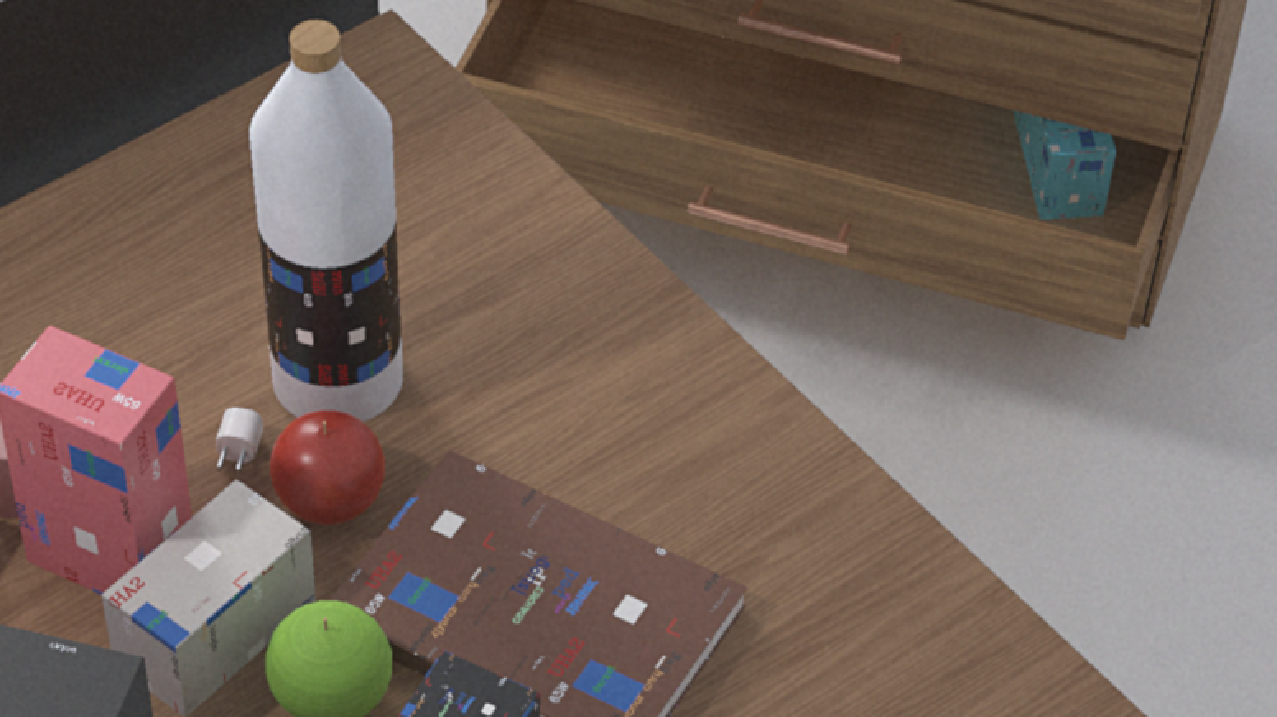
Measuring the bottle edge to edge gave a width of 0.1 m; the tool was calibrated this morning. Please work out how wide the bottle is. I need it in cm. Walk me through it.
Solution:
Actual size ≈ 10.0 cm (your figure)
So the width is 10.0 cm.
